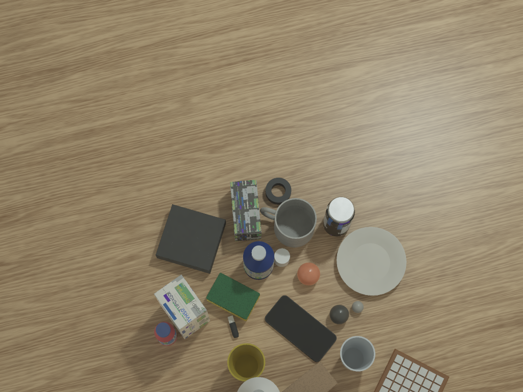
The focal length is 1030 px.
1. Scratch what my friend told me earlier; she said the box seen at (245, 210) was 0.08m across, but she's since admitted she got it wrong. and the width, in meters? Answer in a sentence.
The width of the box seen at (245, 210) is 0.06m.
